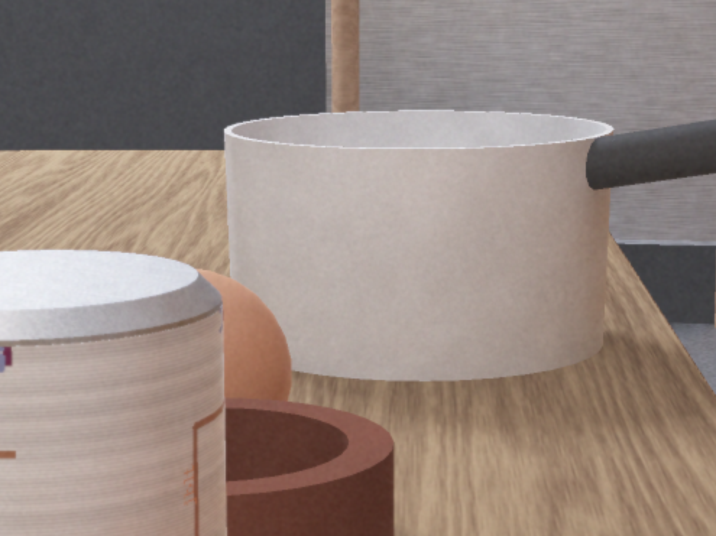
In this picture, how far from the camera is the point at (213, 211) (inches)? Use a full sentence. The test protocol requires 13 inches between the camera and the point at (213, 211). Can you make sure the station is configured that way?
The distance from the camera to the point at (213, 211) is 50 inches.

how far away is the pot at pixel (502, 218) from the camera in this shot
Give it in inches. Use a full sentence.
The distance from the camera to the pot at pixel (502, 218) is 31 inches.

